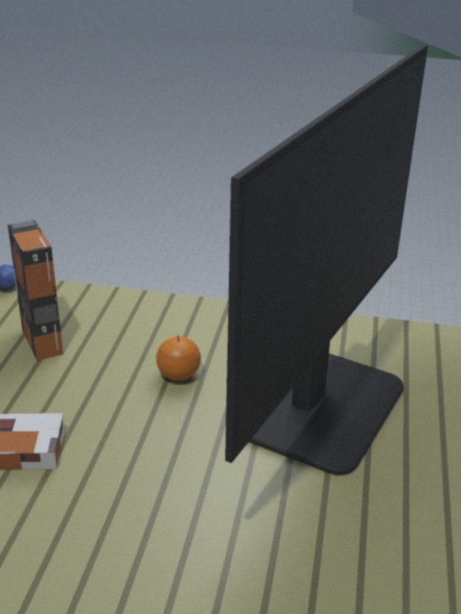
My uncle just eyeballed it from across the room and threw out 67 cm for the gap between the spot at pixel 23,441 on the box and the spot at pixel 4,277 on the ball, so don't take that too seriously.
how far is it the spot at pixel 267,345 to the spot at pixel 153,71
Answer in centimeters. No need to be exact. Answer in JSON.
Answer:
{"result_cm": 424}
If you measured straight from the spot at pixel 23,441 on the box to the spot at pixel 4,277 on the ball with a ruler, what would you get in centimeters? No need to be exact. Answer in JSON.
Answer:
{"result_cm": 39}
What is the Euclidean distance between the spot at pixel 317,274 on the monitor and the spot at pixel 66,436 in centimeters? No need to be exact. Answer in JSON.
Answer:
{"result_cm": 38}
